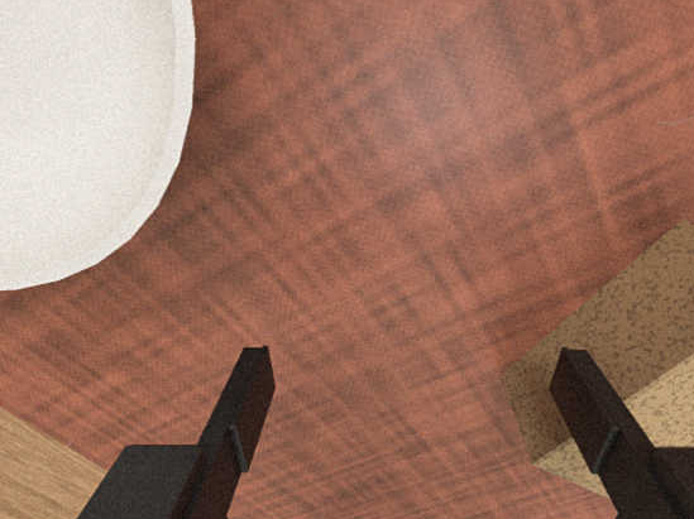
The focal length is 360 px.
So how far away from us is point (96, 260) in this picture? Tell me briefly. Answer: The camera is separated from point (96, 260) by 8.6 cm.
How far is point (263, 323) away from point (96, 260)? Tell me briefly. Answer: The distance from point (263, 323) to point (96, 260) is 6.1 cm.
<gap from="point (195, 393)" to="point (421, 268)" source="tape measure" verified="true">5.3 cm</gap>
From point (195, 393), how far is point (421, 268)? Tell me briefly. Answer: From point (195, 393) to point (421, 268) it is 5.3 cm.
